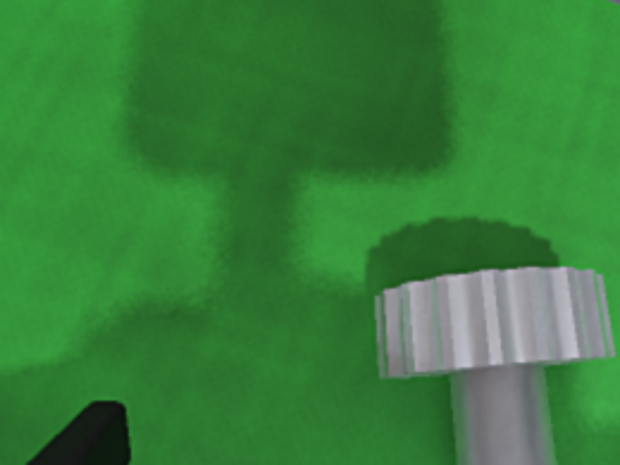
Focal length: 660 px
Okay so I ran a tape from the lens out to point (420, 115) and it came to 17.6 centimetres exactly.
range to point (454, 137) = 17.3 centimetres.
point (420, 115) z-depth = 17.6 centimetres.
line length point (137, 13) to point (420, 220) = 10 centimetres.
